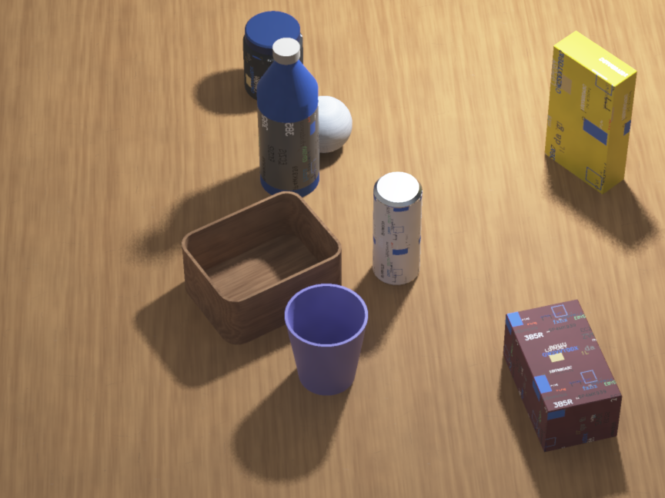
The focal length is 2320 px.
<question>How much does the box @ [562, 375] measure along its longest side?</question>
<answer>~0.15 metres</answer>
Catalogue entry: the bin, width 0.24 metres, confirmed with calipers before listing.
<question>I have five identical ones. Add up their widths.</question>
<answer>1.2 metres</answer>
